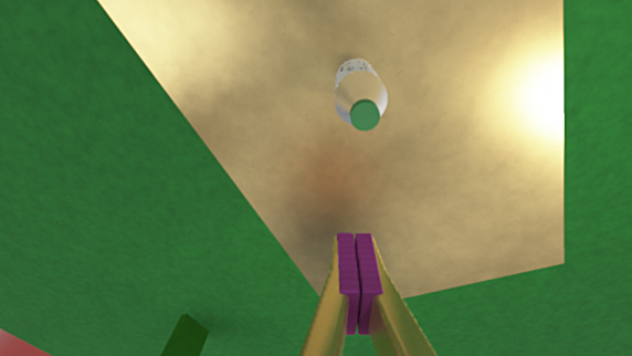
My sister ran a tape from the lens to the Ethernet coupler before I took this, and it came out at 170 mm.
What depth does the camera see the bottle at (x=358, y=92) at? Somewhere near 280 mm.
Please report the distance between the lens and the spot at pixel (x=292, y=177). Close to 534 mm.
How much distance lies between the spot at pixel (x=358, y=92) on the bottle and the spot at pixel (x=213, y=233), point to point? About 1926 mm.
